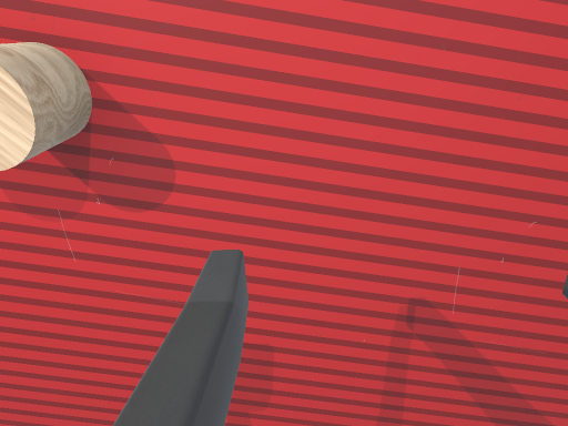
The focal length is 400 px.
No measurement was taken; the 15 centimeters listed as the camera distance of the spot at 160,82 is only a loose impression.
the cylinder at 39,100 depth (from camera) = 17 centimeters.
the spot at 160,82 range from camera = 20 centimeters.
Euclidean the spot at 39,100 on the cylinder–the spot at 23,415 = 27 centimeters.
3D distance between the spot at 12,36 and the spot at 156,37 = 7 centimeters.
